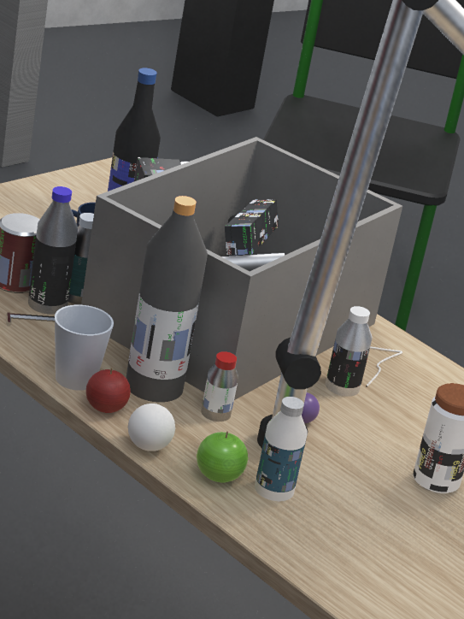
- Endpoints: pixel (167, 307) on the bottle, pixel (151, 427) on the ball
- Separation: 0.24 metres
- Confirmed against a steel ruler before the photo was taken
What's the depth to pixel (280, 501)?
It's 3.08 metres away.
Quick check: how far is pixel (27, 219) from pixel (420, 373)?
I get 0.88 metres.
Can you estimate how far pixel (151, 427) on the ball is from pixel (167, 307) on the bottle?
The answer is 0.24 metres.
